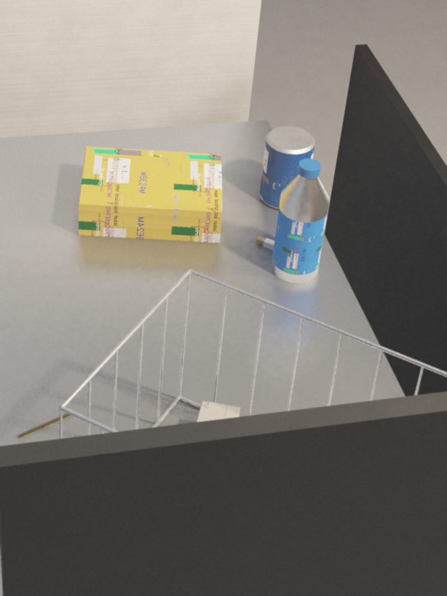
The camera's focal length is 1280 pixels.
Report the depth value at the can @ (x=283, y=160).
about 75.2 inches
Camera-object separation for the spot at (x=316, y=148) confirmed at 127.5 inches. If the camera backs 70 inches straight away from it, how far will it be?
197.5 inches
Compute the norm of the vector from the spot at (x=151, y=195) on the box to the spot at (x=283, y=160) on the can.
about 8.1 inches
